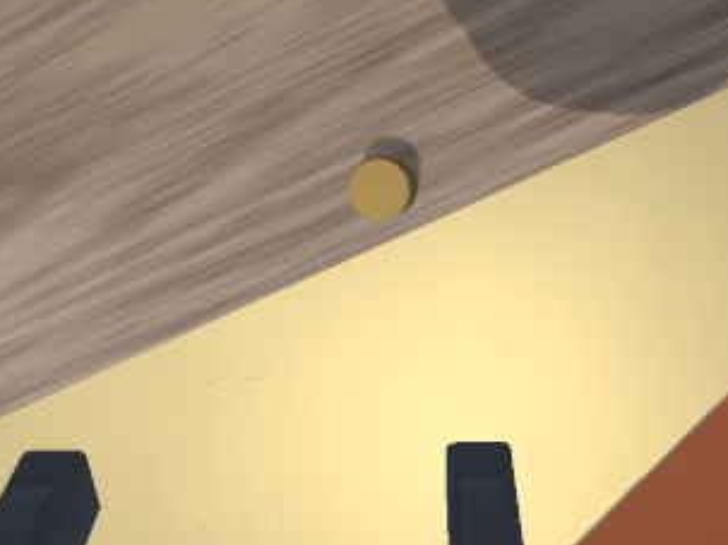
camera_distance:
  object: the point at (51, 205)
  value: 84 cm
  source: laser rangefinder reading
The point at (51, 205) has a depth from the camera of 84 cm.
